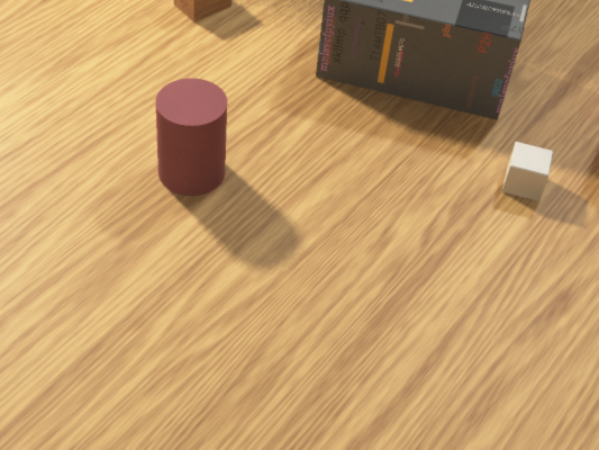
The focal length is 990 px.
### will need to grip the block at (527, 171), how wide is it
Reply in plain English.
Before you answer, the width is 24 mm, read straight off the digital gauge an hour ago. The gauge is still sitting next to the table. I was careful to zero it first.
24 mm, as you mentioned.

